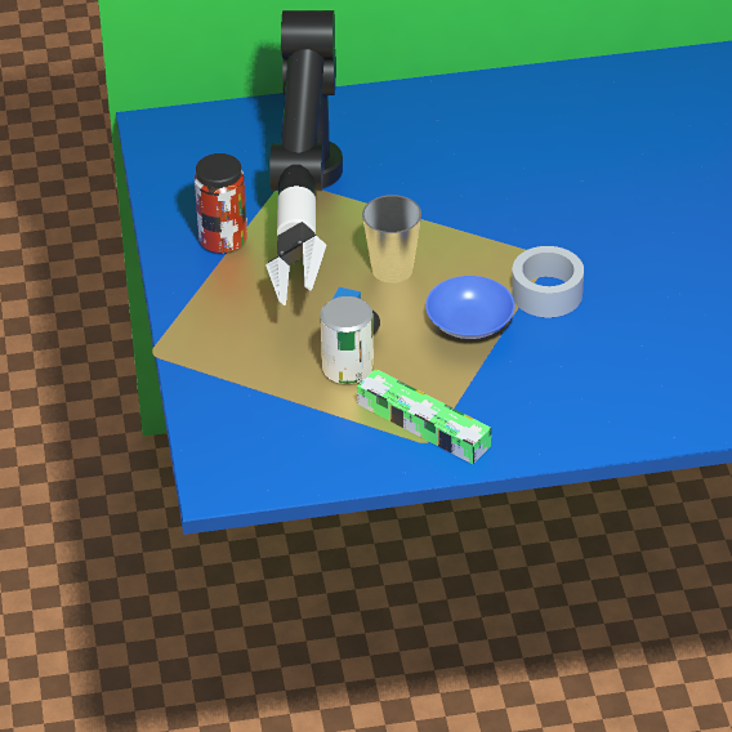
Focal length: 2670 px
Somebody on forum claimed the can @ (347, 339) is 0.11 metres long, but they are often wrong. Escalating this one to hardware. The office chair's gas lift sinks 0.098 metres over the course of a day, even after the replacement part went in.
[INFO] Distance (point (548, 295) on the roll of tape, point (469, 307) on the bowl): 0.12 metres.
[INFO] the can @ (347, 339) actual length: 0.12 metres.
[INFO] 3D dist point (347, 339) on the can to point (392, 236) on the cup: 0.22 metres.
